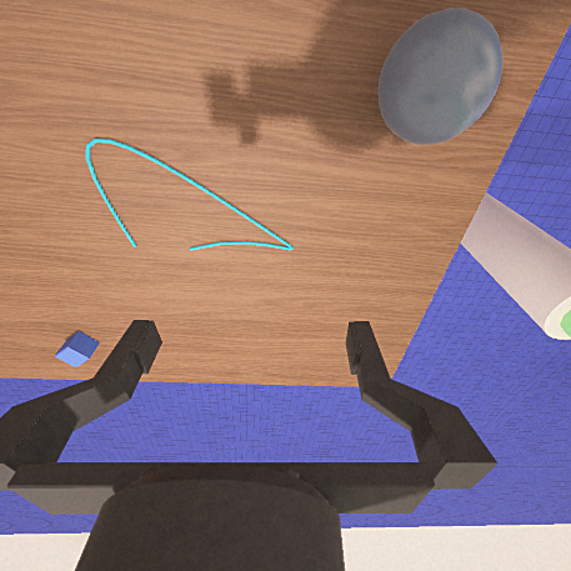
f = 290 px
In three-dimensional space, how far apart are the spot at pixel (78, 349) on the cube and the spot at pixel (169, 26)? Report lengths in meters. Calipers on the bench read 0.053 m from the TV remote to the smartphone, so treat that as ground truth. 0.34 m.
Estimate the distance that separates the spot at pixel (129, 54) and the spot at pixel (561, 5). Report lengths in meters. 0.29 m.
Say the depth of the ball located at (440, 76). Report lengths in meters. 0.15 m.
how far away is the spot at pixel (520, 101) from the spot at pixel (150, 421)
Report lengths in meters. 2.3 m.
